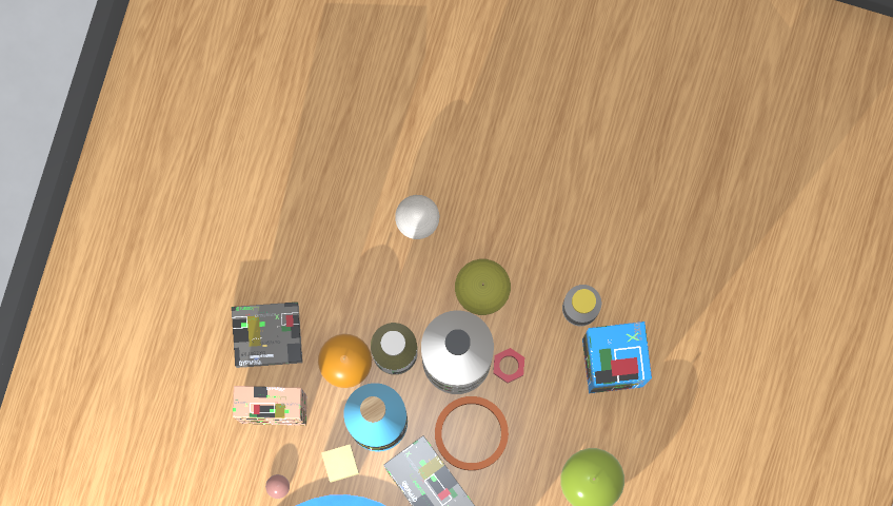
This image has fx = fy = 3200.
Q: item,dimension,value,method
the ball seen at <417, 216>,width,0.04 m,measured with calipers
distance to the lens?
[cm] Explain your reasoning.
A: Real size ≈ 4.0 cm (as stated)
Edges: (395, 217), (438, 217)
Apparent size = 438 - 395 = 43 px
Distance from the camera = focal length · real size / apparent size = 3200 · 4.0 / 43 = 297.7 cm
